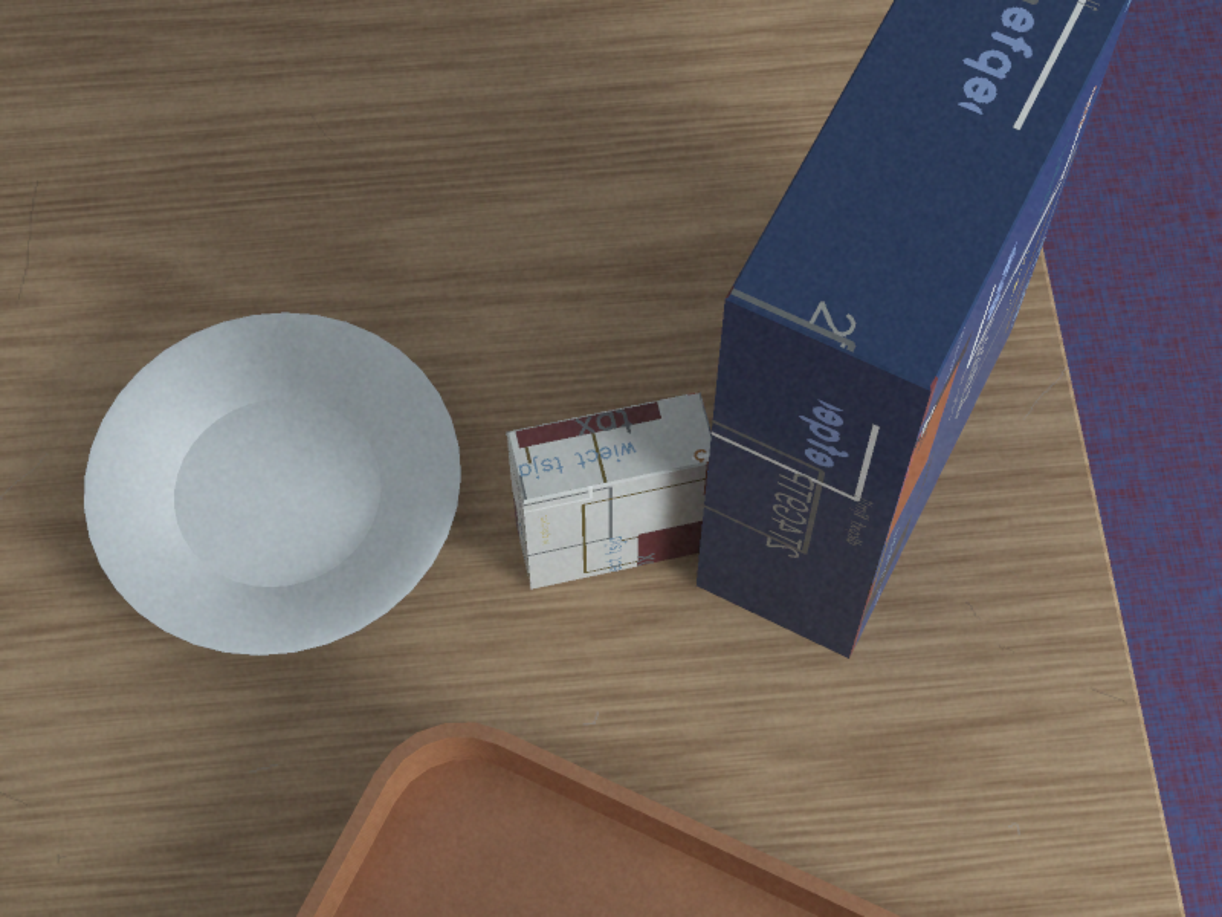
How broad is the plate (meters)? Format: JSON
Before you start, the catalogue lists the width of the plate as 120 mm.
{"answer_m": 0.12}
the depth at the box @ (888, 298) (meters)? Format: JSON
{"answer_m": 0.496}
